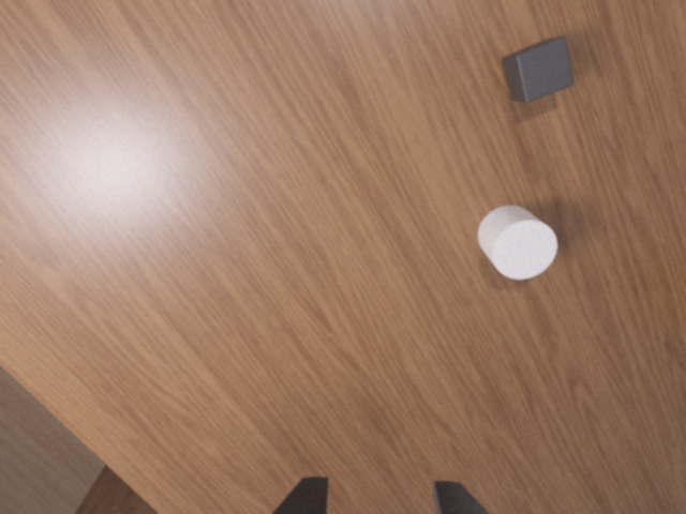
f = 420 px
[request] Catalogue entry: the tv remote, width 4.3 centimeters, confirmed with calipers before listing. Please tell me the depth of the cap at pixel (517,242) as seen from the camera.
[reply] around 24.3 centimeters
